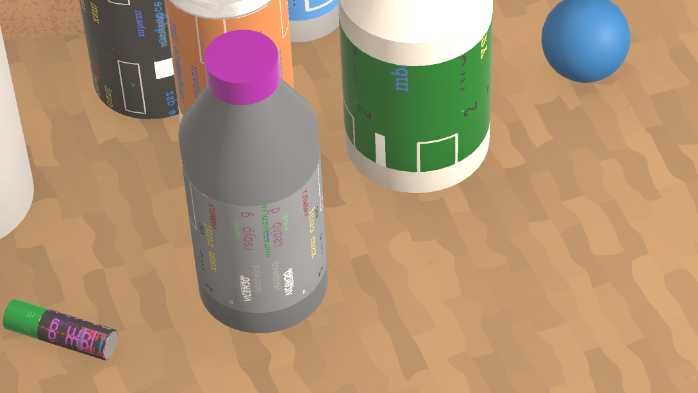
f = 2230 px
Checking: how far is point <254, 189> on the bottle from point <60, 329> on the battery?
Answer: The Euclidean distance from point <254, 189> on the bottle to point <60, 329> on the battery measures 4.9 inches.
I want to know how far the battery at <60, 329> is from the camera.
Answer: In camera coordinates, the battery at <60, 329> has a depth of 38.6 inches.
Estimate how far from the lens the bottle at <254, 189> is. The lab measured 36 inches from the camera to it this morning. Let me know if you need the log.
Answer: The range from the camera to the bottle at <254, 189> is 36 inches.
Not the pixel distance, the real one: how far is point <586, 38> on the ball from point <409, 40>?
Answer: Between point <586, 38> on the ball and point <409, 40>, the distance is 4.8 inches.
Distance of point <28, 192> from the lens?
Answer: The camera is separated from point <28, 192> by 40.8 inches.
